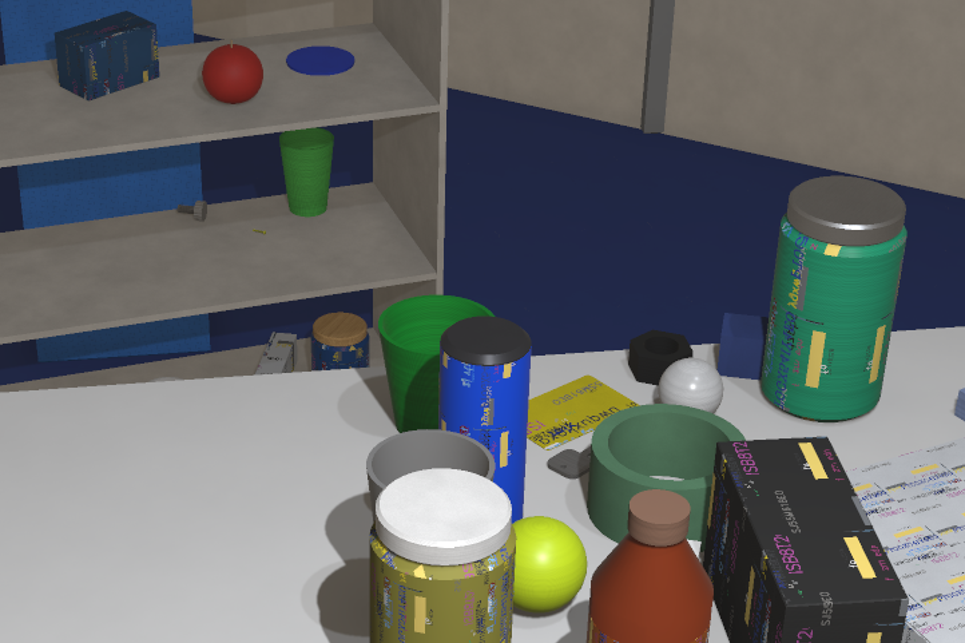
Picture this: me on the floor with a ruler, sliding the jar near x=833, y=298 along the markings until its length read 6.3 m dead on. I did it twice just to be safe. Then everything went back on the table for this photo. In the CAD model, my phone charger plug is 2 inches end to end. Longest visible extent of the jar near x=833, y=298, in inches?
That 6.3 m doesn't fit this picture. I'd estimate 6.3 inches.
